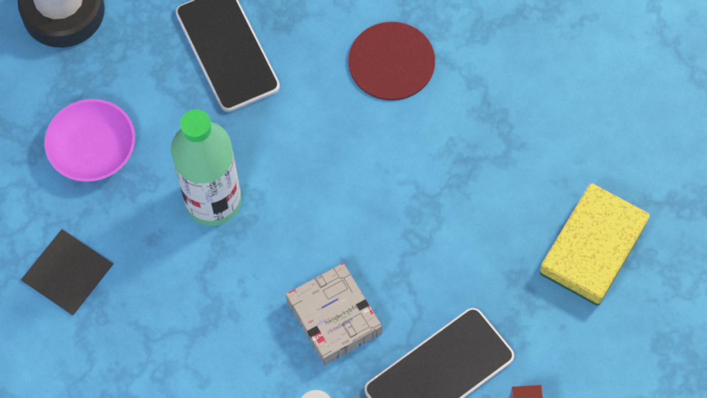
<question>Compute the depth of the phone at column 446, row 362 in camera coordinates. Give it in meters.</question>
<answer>Approximately 1.76m.</answer>
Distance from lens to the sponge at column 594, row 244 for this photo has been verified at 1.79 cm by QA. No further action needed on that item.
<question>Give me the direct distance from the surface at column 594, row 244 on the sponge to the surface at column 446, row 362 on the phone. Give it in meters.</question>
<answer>Approximately 0.2m.</answer>
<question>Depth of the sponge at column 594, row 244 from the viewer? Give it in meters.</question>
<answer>Roughly 1.79m. The 1.79 cm figure must have the wrong number or unit.</answer>
